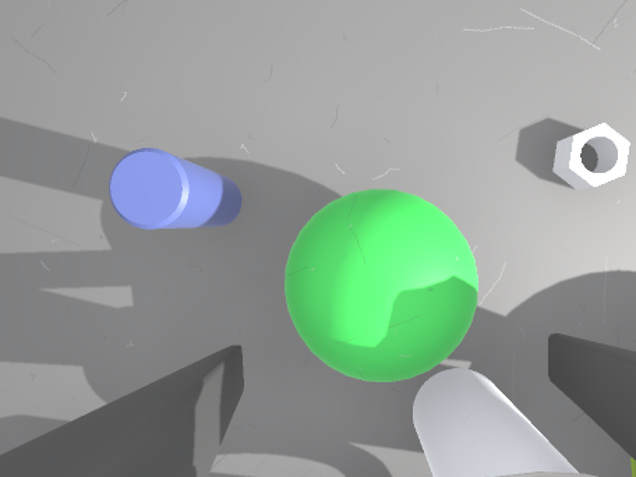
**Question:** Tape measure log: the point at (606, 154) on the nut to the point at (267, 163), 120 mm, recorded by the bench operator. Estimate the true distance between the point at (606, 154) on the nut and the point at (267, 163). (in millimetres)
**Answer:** 120 mm.

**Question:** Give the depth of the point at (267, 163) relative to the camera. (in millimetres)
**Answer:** ~139 mm.

